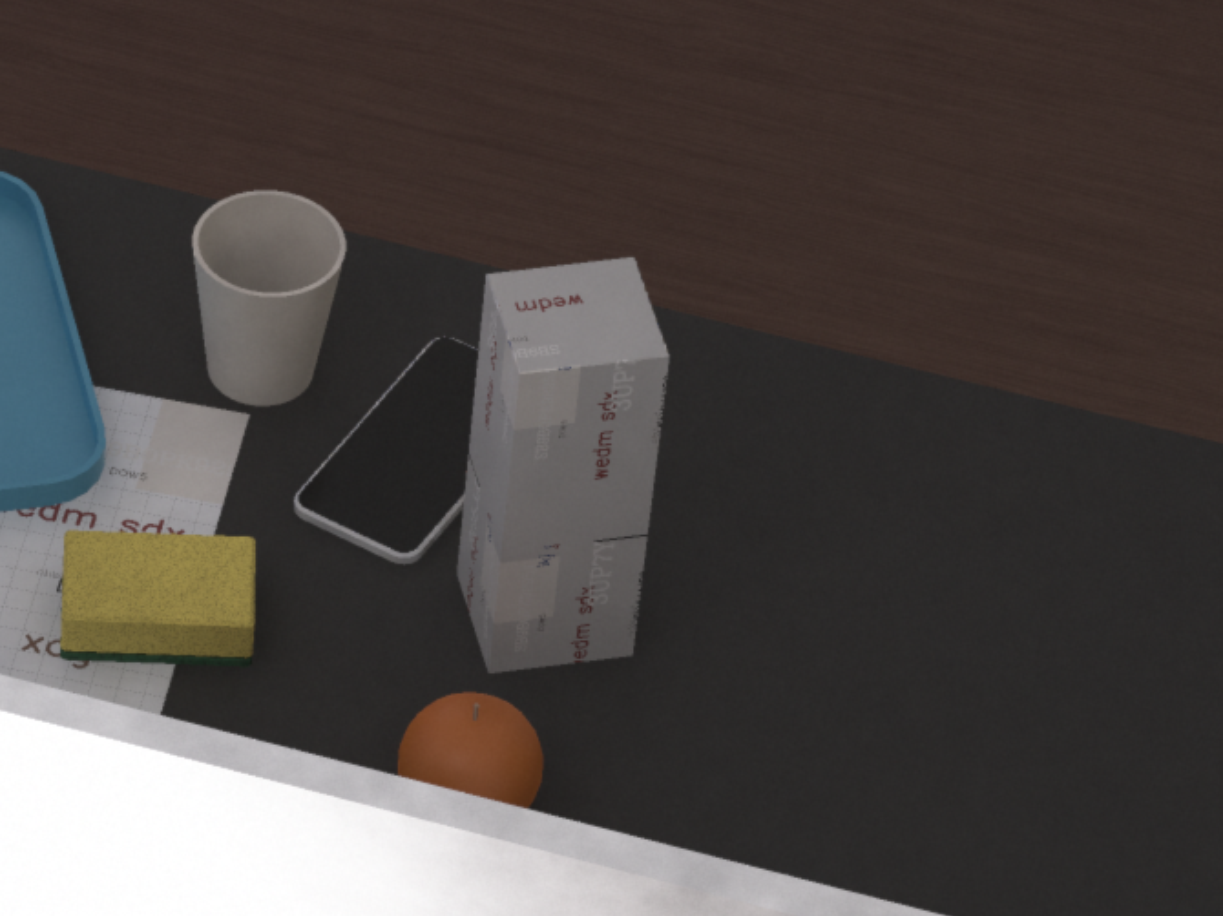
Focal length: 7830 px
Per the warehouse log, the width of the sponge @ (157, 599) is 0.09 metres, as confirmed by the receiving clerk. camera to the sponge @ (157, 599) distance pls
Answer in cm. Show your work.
True span = 9.0 cm (from the question)
Opposite edges: (156, 663), (161, 533)
Span in pixels = √((161 - 156)² + (663 - 533)²) = 130 px
Distance = focal length · true span / span in pixels = 7830 · 9.0 / 130 = 542.1 cm
